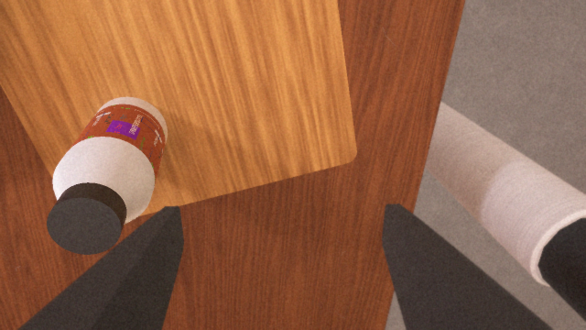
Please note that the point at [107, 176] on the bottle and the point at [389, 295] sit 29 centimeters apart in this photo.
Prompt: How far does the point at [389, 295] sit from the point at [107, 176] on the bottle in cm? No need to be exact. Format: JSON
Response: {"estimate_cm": 29}

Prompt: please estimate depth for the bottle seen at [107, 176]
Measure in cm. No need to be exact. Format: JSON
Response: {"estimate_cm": 19}

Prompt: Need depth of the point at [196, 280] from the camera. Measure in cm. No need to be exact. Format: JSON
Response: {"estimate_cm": 34}

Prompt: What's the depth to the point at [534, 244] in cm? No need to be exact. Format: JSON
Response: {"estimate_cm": 37}

